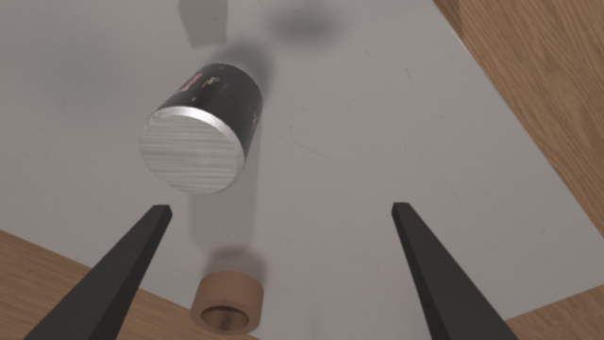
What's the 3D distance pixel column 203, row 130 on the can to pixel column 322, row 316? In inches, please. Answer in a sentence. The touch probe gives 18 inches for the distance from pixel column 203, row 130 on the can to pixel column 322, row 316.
The vector from pixel column 203, row 130 on the can to pixel column 322, row 316 has a length of 18 inches.
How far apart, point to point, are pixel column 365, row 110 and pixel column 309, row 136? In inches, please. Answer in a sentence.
Measured in 3D, the distance from pixel column 365, row 110 to pixel column 309, row 136 is 2.5 inches.
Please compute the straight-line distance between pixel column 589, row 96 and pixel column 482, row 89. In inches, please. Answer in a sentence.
The vector from pixel column 589, row 96 to pixel column 482, row 89 has a length of 46 inches.
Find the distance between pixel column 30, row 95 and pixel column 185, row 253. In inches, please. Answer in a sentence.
The vector from pixel column 30, row 95 to pixel column 185, row 253 has a length of 10.3 inches.
